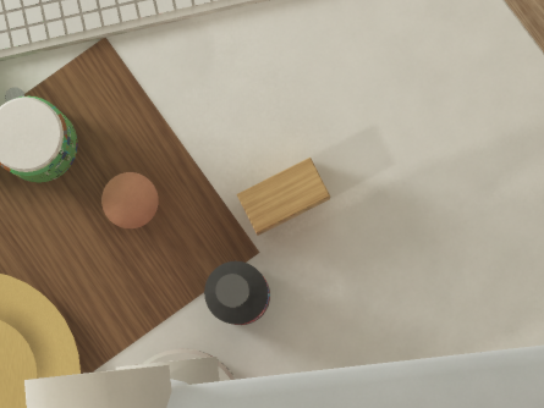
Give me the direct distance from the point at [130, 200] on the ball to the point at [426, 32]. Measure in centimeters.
About 35 centimetres.
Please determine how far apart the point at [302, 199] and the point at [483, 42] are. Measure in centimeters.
It's about 25 centimetres.
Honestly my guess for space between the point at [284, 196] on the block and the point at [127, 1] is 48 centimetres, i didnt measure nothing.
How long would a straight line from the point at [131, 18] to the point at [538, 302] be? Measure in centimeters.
About 50 centimetres apart.
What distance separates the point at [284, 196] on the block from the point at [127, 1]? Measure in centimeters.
26 centimetres or so.
